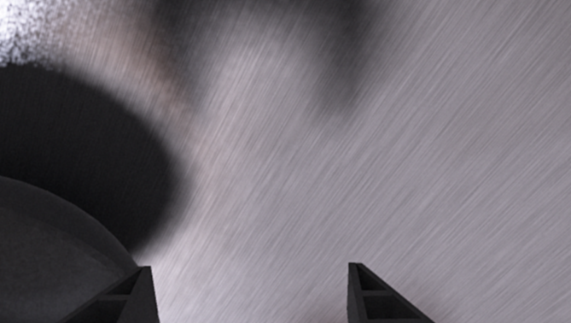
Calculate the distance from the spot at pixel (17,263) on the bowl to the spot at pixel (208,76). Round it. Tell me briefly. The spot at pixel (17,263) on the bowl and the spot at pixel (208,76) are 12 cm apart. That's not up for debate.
Using the given value, 12 cm.
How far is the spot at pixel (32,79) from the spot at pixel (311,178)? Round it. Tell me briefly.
10 cm
